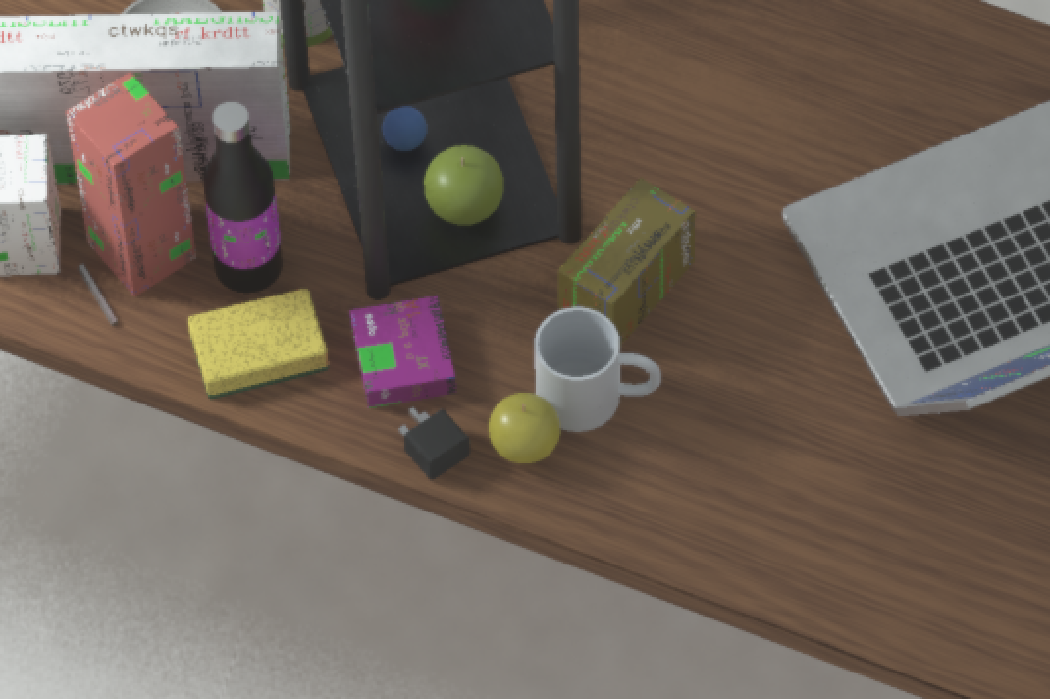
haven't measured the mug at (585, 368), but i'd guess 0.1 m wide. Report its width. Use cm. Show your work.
Distance from the camera: about 434.1 cm
Edges: (540, 396), (619, 340)
Size in the image = sqrt((619 - 540)^2 + (396 - 340)^2) = 97 px
Focal length: about 5070 px
Real size = distance from the camera * size in the image / focal length = 434.1 * 97 / 5070 = 8.3 cm
